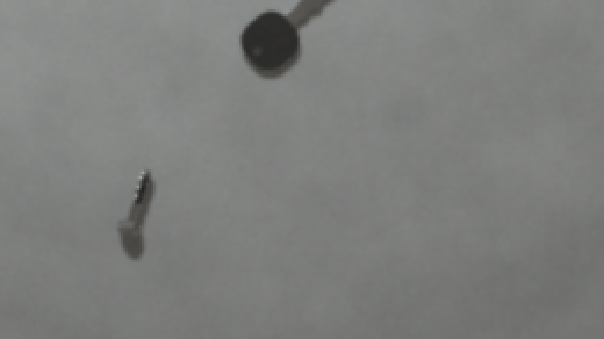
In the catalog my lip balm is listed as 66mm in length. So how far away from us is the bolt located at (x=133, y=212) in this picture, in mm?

316

